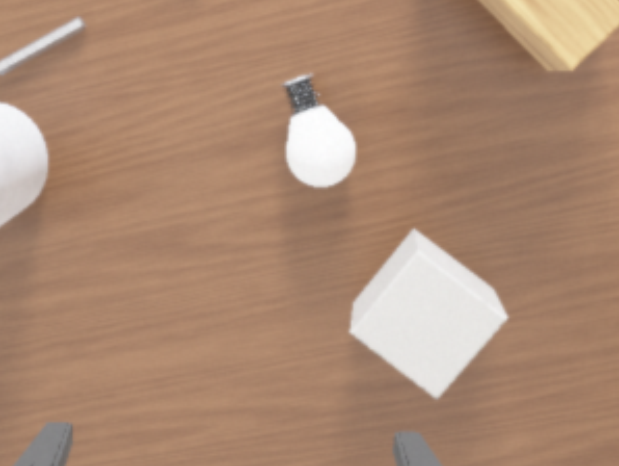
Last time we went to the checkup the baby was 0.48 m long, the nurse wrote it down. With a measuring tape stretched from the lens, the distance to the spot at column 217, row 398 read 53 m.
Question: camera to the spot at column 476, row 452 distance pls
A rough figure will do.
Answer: ~0.42 m

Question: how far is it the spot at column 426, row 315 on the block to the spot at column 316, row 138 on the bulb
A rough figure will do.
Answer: ~0.09 m

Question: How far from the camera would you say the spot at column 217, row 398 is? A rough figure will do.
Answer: About 0.43 m, going by the photo. Is 53 m a typo?

